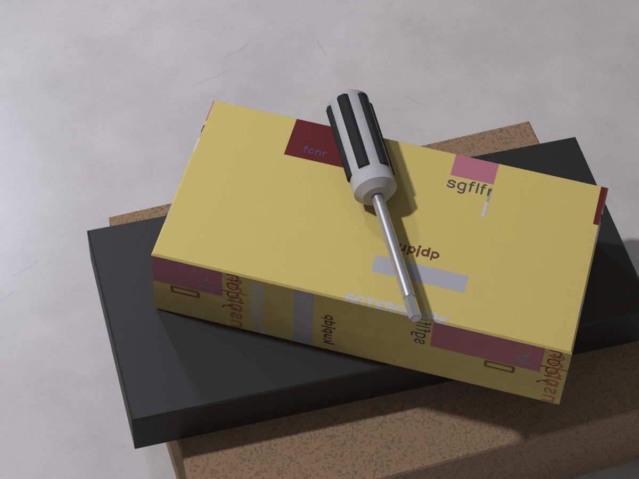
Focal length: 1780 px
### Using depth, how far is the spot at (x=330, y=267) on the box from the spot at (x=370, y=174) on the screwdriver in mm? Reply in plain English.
From the spot at (x=330, y=267) on the box to the spot at (x=370, y=174) on the screwdriver it is 41 mm.

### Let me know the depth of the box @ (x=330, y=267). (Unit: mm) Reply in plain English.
The camera is separated from the box @ (x=330, y=267) by 713 mm.

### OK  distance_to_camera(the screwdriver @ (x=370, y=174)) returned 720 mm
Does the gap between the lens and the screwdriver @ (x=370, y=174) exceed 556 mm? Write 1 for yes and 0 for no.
1

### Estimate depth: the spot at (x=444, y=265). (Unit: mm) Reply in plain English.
The camera sees the spot at (x=444, y=265) at a depth of 717 mm.

